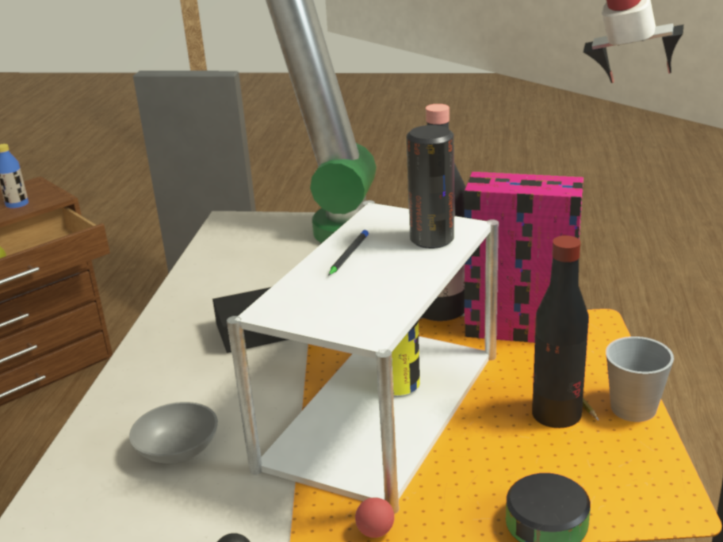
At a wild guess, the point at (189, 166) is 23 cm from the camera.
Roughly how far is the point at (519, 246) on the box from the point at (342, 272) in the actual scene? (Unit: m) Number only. 0.268
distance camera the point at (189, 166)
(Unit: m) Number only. 2.72
